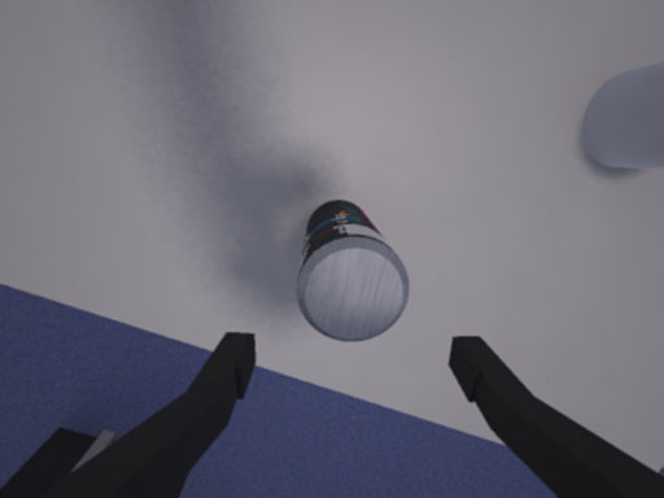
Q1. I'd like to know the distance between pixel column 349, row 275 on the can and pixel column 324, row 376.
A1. 0.206 metres

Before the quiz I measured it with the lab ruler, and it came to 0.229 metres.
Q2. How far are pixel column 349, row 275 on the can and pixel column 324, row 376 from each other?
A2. 0.229 metres

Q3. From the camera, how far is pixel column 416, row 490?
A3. 1.37 metres

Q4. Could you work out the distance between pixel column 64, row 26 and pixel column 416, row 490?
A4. 1.732 metres

